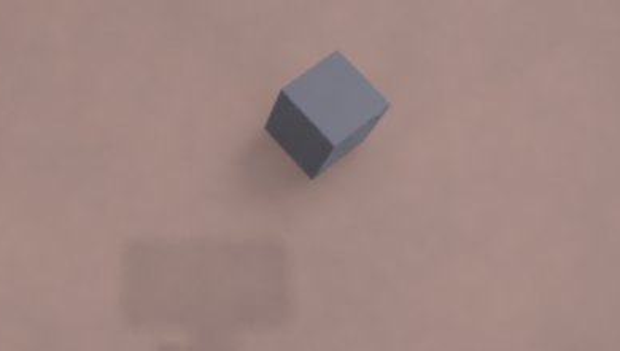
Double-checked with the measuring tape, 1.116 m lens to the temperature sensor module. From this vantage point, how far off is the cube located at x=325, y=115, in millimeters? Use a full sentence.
Along the camera's viewing axis, the cube located at x=325, y=115 is 235 mm out.
